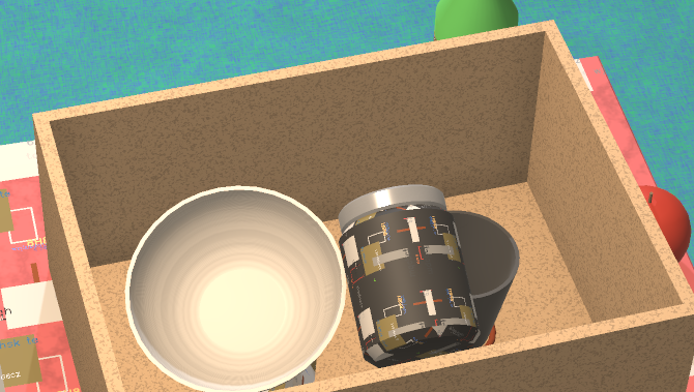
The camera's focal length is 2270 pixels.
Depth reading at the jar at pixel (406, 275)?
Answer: approx. 153 centimeters
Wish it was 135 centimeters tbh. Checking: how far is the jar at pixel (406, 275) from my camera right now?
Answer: approx. 153 centimeters
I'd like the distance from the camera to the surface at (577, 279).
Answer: approx. 175 centimeters
